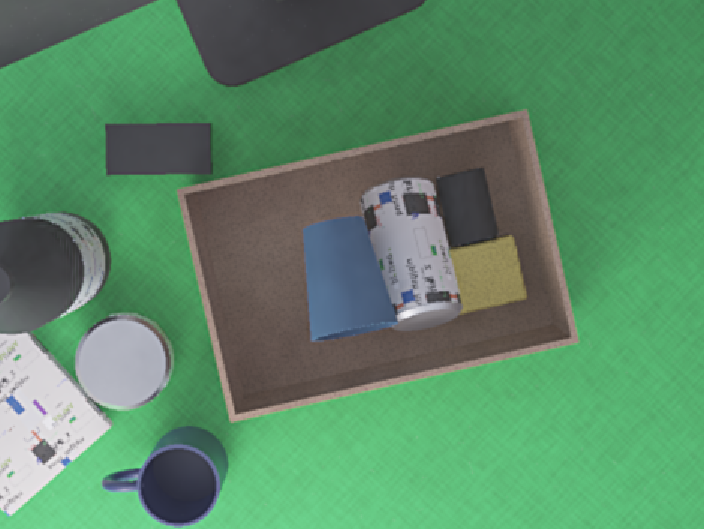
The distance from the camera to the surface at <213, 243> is 1.48 meters.
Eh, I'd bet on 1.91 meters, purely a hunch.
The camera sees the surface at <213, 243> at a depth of 1.48 meters.
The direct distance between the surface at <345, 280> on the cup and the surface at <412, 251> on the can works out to 0.08 meters.
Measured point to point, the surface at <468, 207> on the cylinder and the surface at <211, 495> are 0.35 meters apart.
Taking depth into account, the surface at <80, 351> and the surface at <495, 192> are 0.4 meters apart.
